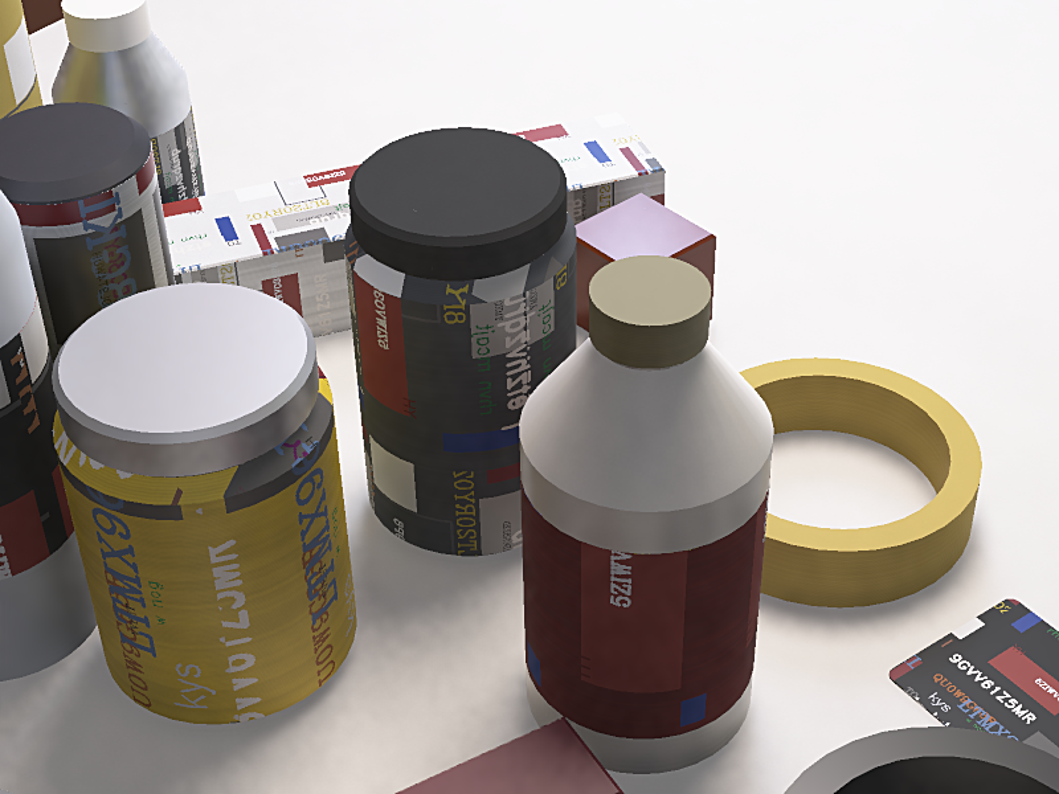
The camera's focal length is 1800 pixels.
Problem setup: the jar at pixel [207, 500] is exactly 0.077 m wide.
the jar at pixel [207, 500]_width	0.077 m
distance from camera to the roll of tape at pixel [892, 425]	0.644 m
